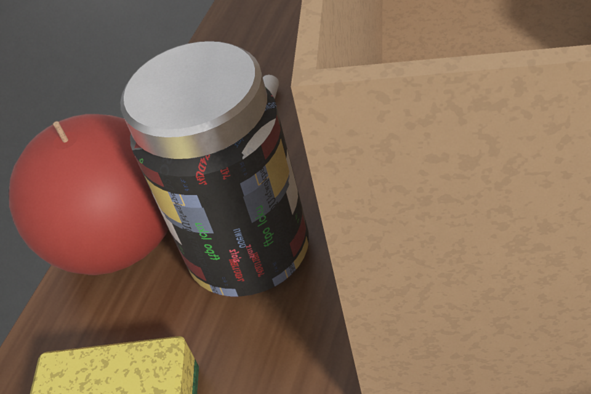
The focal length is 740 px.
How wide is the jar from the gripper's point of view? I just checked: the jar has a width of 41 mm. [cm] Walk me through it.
Physical size: about 4.1 cm (given)
Answer: 4.1 cm
